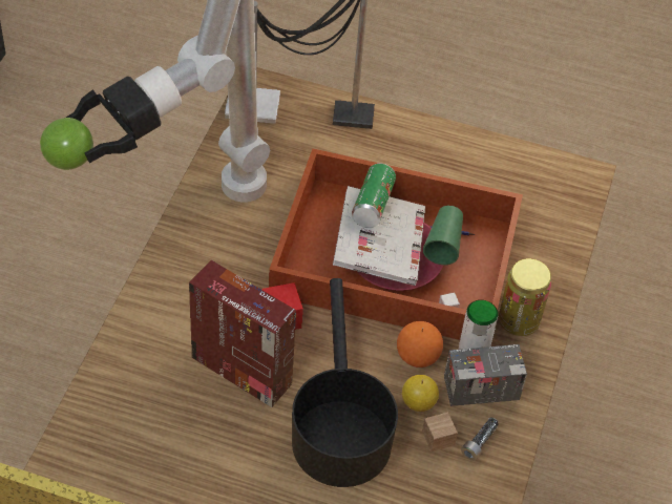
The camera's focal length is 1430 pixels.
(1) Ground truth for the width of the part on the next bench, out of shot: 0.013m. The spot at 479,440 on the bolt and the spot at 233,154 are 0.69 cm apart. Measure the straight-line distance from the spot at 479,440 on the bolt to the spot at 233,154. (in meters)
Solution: That 0.69 cm doesn't fit this picture. I'd estimate 0.69m.
